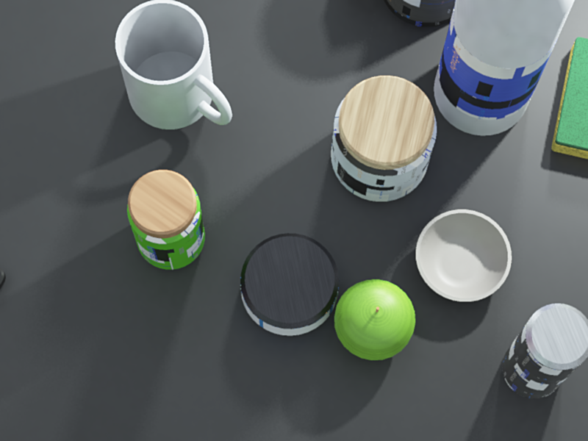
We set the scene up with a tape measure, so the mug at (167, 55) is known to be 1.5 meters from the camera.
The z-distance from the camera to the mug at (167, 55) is 1.5 meters.
